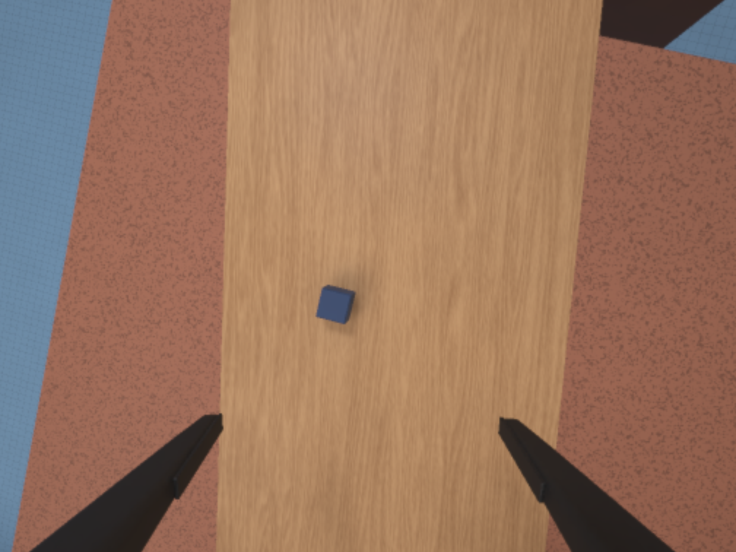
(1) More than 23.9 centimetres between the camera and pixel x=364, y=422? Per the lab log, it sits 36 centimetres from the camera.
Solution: Yes
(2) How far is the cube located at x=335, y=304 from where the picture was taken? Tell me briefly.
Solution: Depth: 32.6 centimetres.
